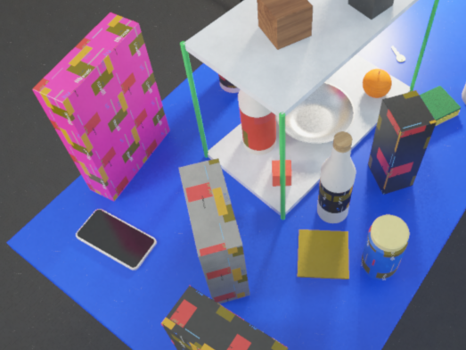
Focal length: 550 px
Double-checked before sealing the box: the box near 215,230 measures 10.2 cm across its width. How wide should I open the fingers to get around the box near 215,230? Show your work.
Physical span ≈ 10.2 cm (given)
No estimate is needed, so the answer is 10.2 cm.
